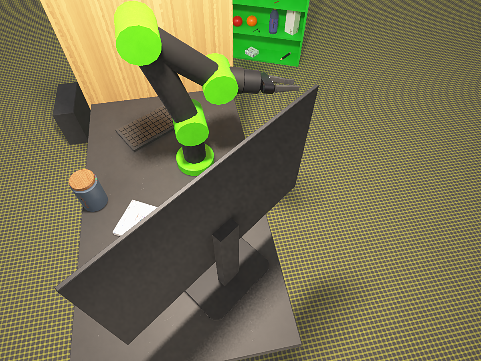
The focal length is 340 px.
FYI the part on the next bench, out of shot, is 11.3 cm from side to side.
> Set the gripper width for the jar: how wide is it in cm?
7.6 cm
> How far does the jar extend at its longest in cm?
13.7 cm
